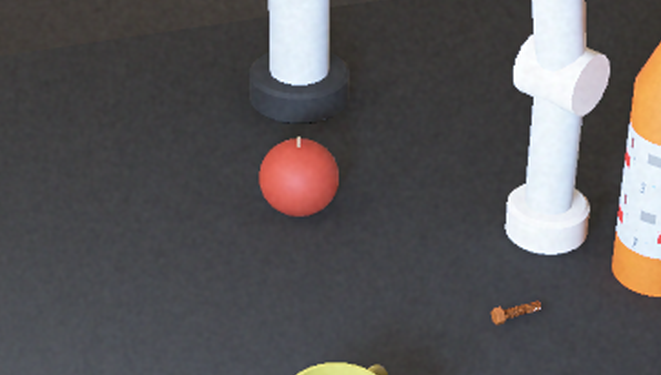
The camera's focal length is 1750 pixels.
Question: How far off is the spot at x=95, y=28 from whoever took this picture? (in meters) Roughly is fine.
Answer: 3.2 m.

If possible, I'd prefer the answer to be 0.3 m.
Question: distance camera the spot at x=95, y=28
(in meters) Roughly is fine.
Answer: 3.2 m.

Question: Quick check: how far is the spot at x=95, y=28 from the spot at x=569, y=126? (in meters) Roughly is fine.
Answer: 1.8 m.

